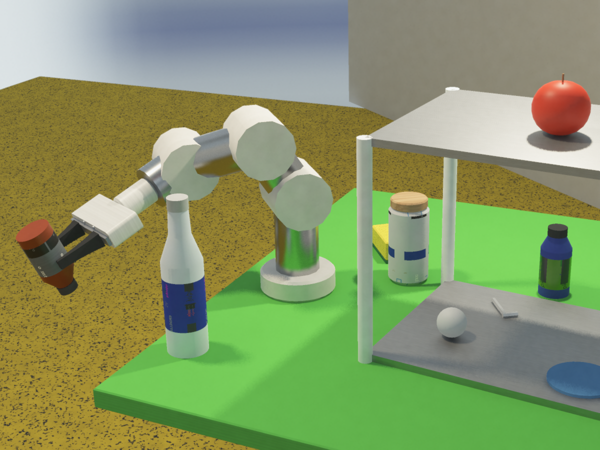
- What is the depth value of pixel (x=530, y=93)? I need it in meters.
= 4.86
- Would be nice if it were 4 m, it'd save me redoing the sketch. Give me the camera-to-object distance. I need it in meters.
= 4.86
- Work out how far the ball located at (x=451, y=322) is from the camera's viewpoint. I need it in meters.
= 1.46
